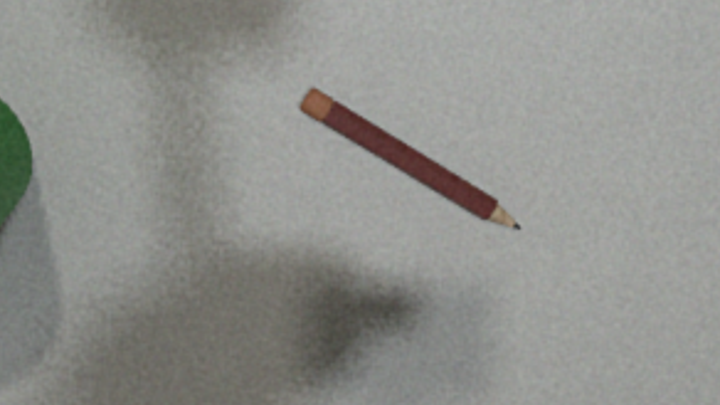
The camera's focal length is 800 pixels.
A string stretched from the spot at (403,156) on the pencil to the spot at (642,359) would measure 14.1 cm.
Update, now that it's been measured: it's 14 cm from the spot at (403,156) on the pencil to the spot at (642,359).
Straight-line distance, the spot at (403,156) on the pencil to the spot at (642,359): 14 cm.
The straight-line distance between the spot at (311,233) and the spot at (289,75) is 6.3 cm.
